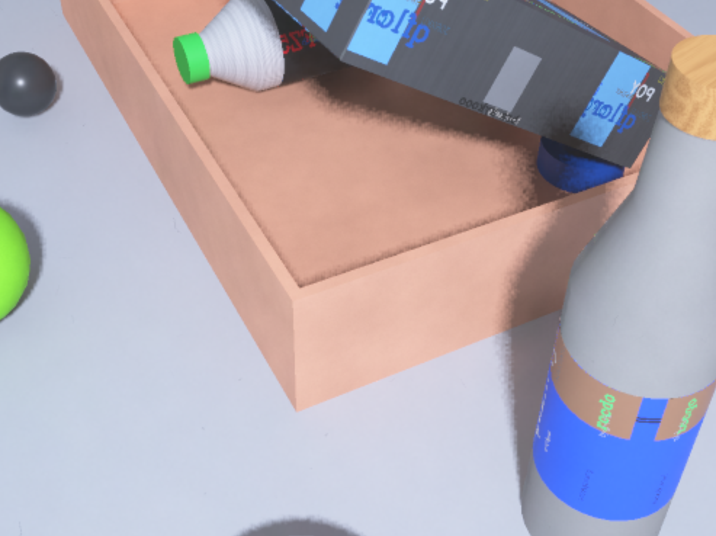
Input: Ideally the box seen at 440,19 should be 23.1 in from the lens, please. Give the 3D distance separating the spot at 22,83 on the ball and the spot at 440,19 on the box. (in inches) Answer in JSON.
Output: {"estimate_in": 11.4}
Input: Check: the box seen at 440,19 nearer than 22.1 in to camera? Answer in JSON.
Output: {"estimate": true}
